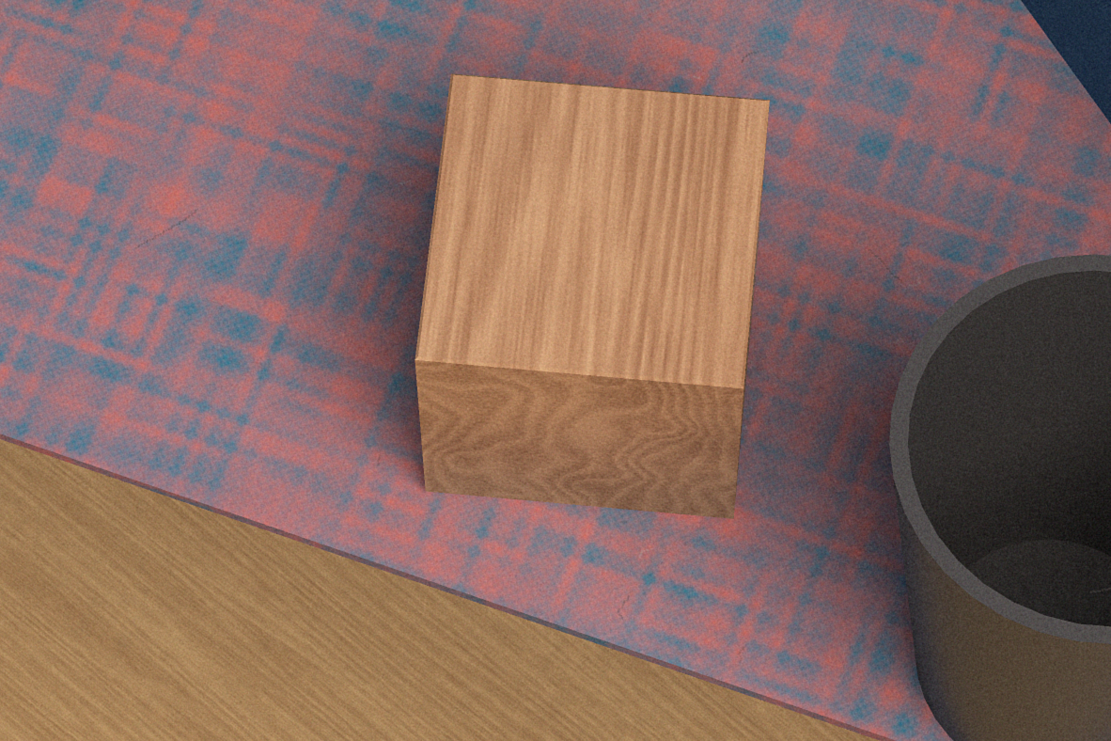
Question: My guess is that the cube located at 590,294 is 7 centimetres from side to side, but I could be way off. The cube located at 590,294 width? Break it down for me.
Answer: Depth ≈ 76.6 cm
Edge pixels: (425, 280), (752, 309)
Apparent size = √((752 - 425)² + (309 - 280)²) = 328 px
Focal length ≈ 4400 px
True size = depth × apparent size / focal length = 76.6 × 328 / 4400 = 5.7 cm
